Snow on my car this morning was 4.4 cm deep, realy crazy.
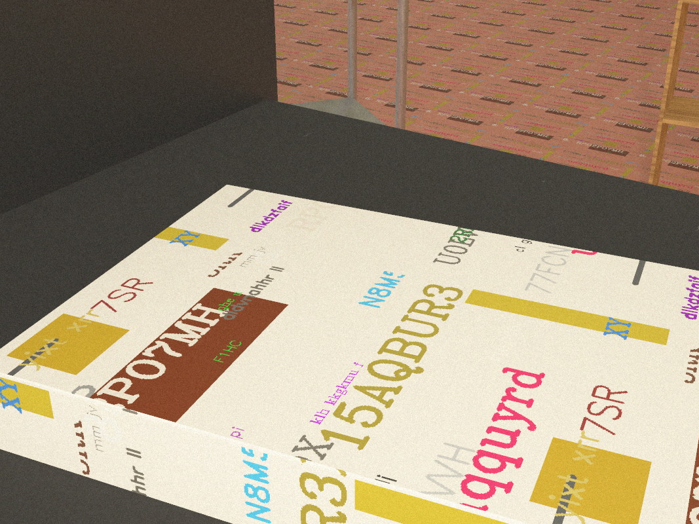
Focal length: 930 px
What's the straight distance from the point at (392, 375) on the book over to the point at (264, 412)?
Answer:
4.5 cm.
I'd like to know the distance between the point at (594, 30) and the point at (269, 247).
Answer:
373.3 cm.
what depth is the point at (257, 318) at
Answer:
33.8 cm.
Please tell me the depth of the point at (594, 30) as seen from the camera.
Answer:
384.1 cm.
